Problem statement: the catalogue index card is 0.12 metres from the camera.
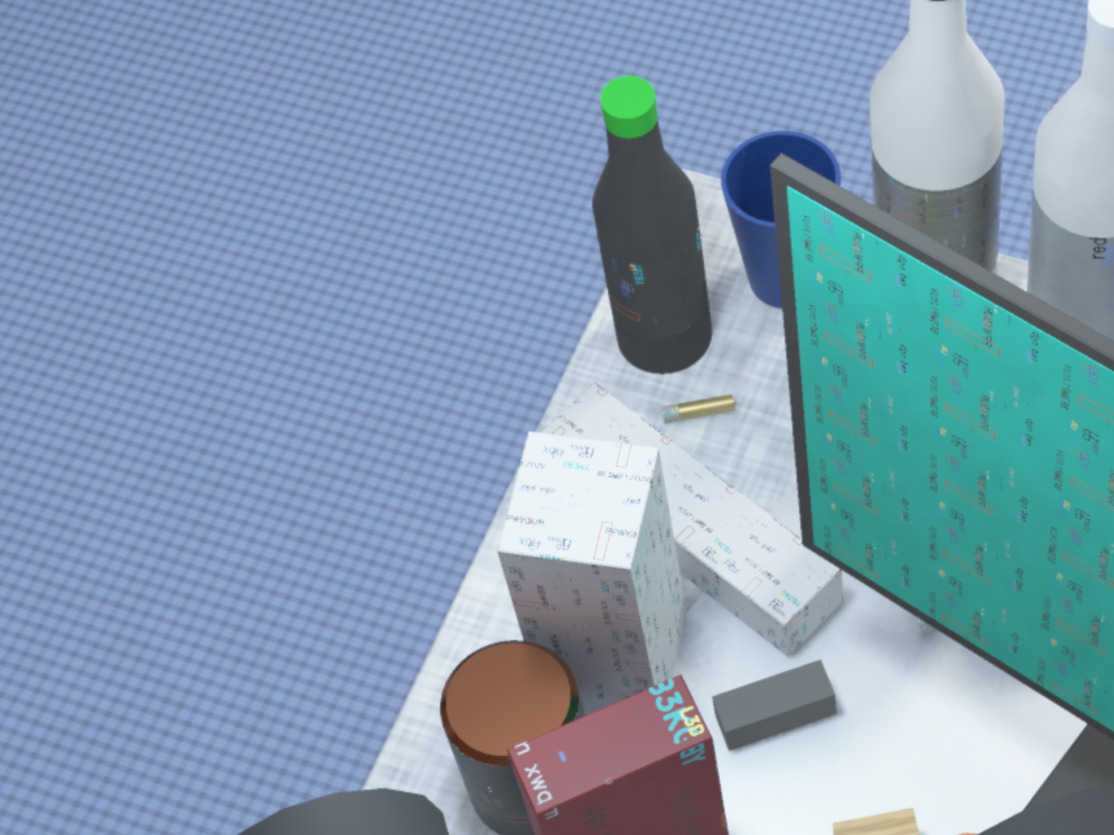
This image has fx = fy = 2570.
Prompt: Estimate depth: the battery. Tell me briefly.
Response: 1.56 metres from the camera.

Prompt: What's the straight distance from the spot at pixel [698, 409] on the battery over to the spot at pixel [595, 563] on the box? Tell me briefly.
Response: Straight line: 0.27 metres.

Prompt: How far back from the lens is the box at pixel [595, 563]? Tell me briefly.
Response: About 1.31 metres from the camera.

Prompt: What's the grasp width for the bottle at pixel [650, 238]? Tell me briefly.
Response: Just about 0.06 metres.

